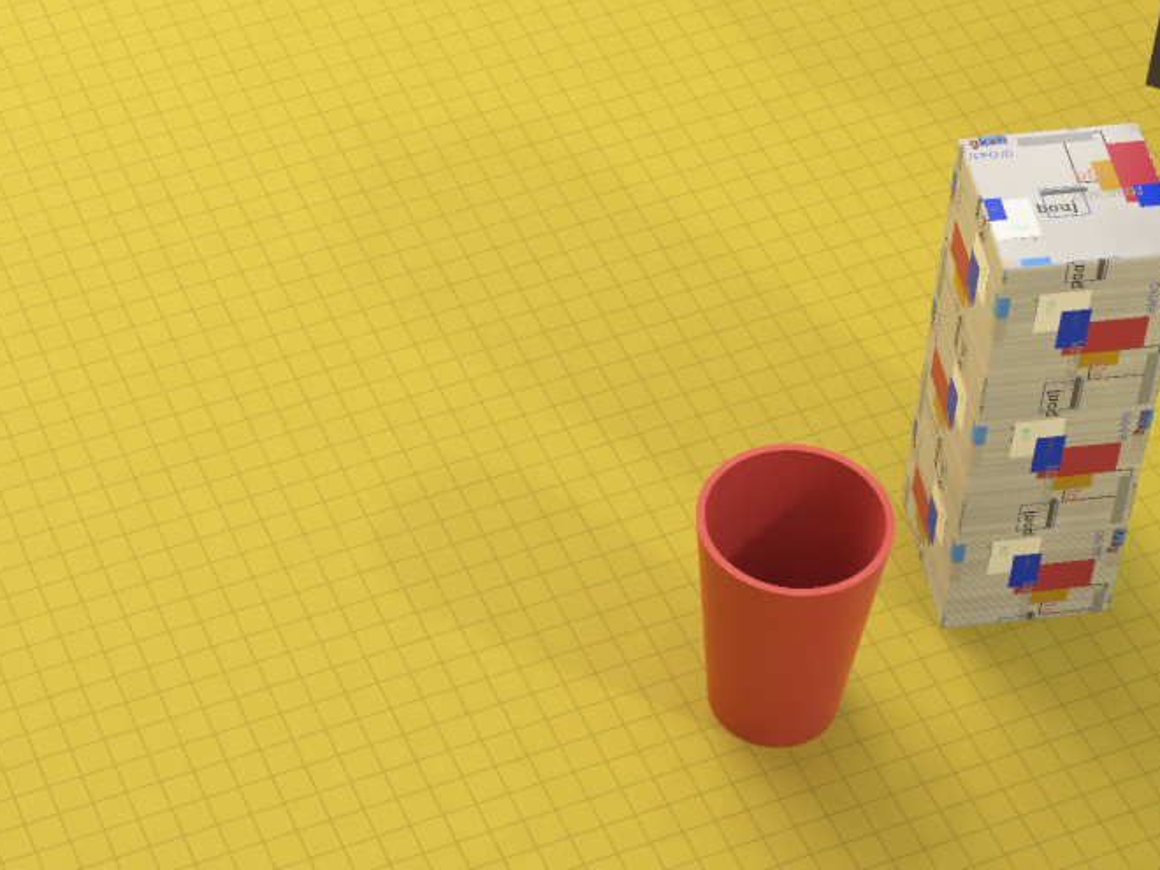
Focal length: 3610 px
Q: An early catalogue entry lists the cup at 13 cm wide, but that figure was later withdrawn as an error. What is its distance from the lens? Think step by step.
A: Real size ≈ 6.0 cm
Endpoints: (702, 595), (874, 595)
Size in pixels = 874 − 702 = 172 px
Distance = focal length × real size ÷ size in pixels = 3610 × 6.0 ÷ 172 = 125.9 cm
